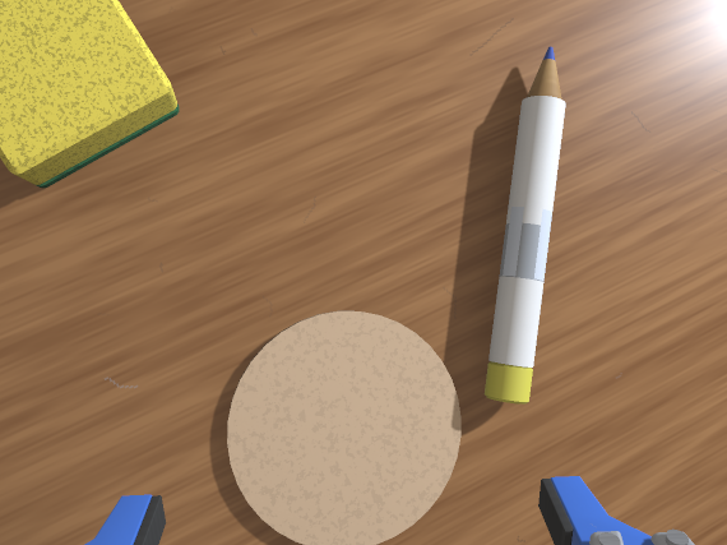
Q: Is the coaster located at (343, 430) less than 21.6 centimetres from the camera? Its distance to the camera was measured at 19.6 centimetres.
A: Yes.
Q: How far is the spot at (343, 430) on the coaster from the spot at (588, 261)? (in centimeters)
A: 10.1 centimetres.
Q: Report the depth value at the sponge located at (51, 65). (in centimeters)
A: 16.3 centimetres.
